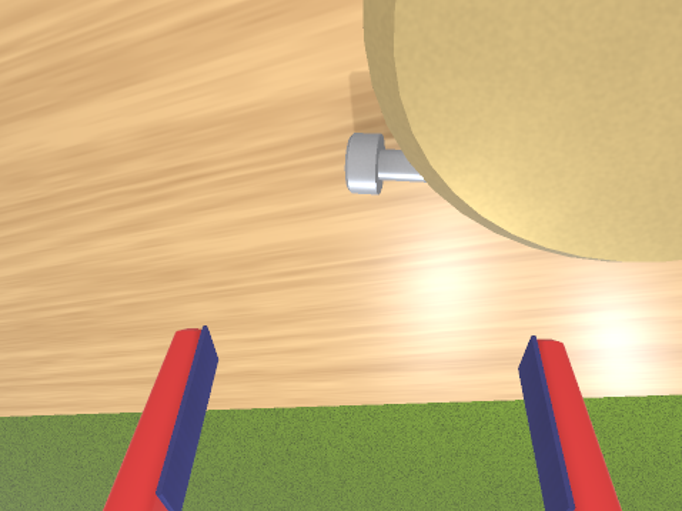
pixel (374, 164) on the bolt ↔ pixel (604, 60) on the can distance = 14 centimetres
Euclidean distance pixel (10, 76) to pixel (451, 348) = 24 centimetres
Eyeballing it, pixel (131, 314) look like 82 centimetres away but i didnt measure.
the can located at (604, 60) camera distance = 5 centimetres
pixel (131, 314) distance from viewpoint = 33 centimetres
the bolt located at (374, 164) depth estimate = 19 centimetres
